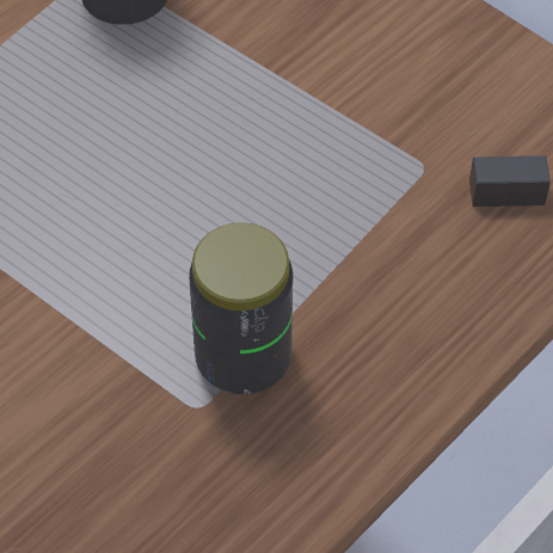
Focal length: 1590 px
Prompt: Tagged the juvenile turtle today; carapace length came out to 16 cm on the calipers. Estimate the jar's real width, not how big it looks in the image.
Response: 7.7 cm

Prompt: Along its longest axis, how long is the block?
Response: 6.9 cm

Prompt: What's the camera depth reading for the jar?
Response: 119.7 cm

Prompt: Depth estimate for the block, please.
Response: 138.4 cm

